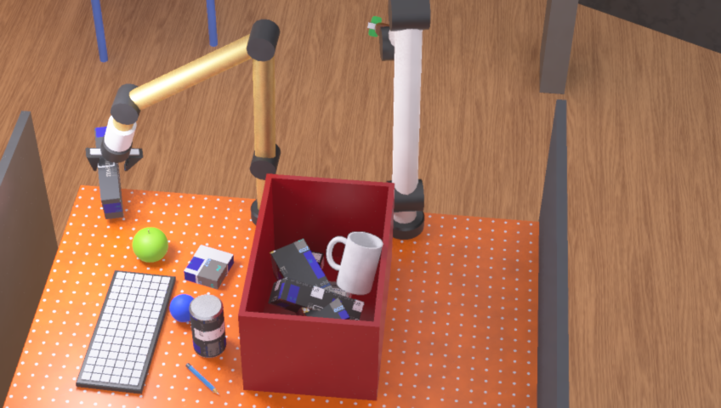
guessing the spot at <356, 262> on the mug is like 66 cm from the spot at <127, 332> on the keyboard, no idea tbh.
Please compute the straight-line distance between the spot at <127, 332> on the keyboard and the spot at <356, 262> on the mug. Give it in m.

0.5 meters

